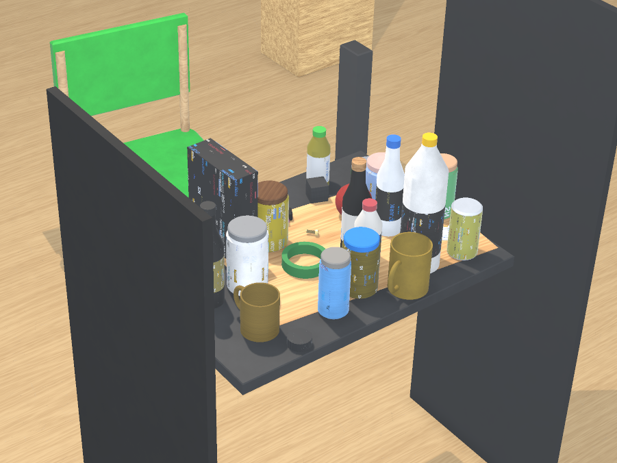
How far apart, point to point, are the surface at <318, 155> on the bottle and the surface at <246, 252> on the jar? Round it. My estimate is 0.4 metres.
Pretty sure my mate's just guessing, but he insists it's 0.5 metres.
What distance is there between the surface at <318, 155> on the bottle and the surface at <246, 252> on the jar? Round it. Straight line: 0.4 metres.
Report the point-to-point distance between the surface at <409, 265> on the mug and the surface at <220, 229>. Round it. 0.4 metres or so.
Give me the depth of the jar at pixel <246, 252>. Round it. It's about 2.6 metres away.
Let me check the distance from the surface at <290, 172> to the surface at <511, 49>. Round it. I get 1.9 metres.
